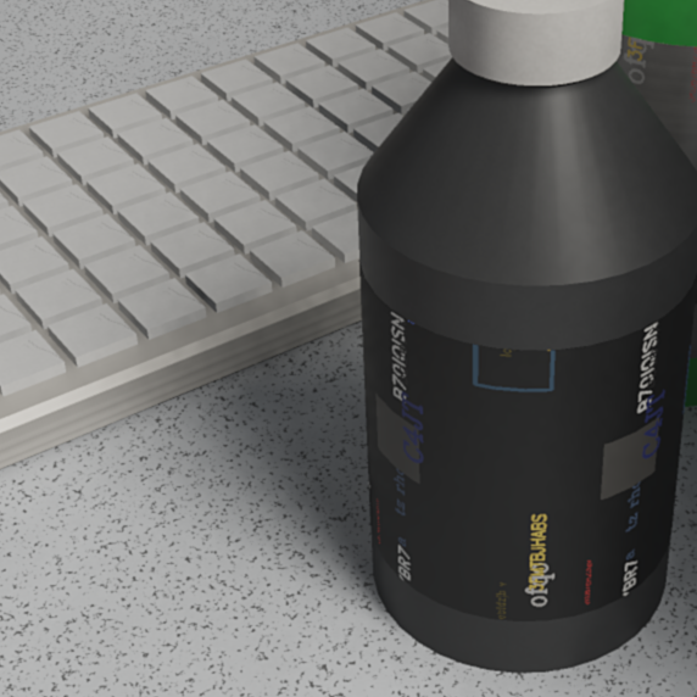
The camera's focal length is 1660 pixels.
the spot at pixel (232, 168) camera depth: 474 millimeters.
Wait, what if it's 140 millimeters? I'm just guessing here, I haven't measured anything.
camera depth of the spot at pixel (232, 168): 474 millimeters.
